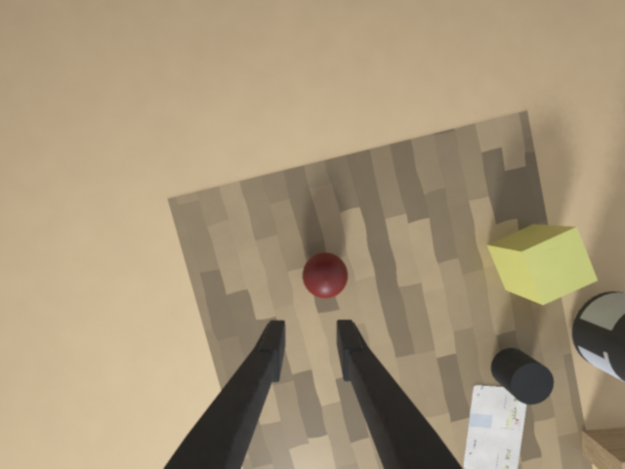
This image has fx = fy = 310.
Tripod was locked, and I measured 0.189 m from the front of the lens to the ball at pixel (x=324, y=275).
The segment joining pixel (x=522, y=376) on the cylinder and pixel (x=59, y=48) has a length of 0.375 m.
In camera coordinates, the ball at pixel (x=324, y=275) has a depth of 0.189 m.
